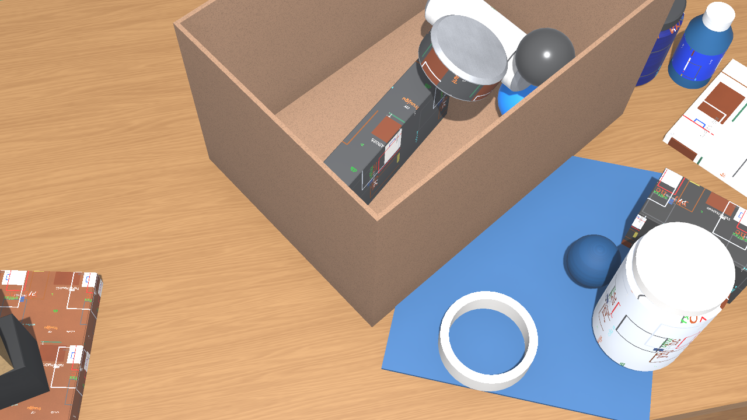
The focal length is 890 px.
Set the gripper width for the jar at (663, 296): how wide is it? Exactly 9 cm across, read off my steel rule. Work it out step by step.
Actual span ≈ 9.0 cm (your figure)
There's nothing to calculate: the width is 9.0 cm.
